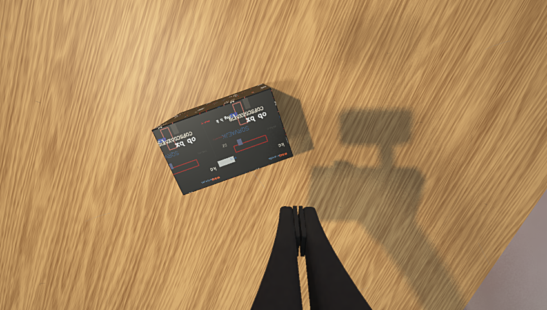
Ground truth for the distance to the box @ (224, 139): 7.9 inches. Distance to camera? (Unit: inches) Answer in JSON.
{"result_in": 7.9}
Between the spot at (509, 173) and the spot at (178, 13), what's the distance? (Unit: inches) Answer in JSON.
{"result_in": 16.4}
